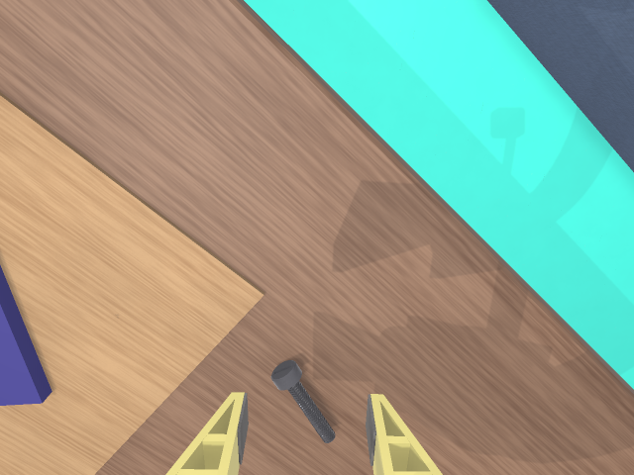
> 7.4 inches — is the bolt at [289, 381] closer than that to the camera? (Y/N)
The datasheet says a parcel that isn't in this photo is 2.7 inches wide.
N.
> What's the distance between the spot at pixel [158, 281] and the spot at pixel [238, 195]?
About 2.4 inches.
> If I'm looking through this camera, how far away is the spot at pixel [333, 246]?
About 9 inches.
